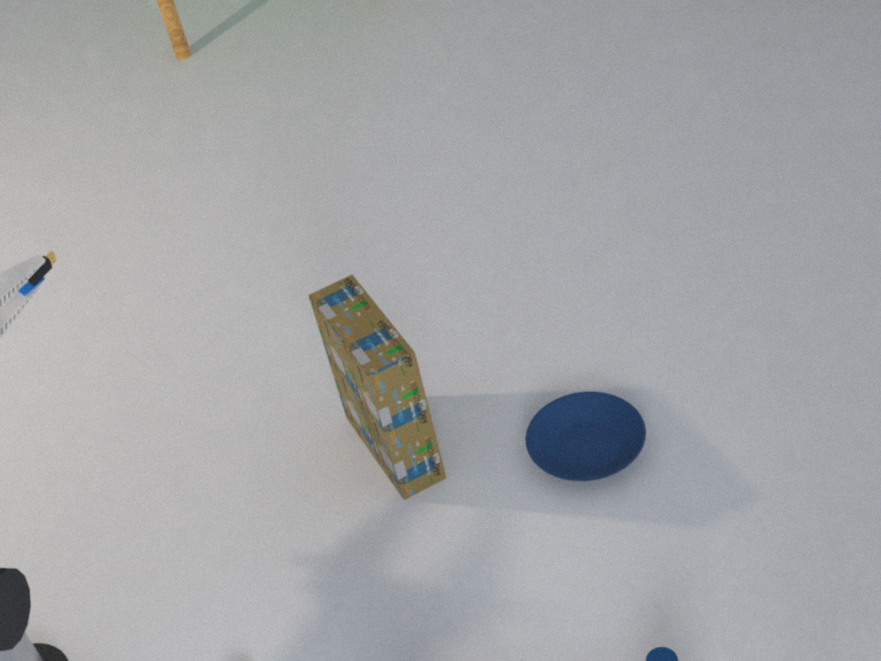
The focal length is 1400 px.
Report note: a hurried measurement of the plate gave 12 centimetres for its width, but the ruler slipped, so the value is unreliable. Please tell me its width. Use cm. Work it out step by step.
Distance from the camera ≈ 165.4 cm
Edges: (526, 436), (645, 436)
Size in the image = 645 − 526 = 119 px
Physical size = distance from the camera × size in the image ÷ focal length = 165.4 × 119 ÷ 1400 = 14.1 cm
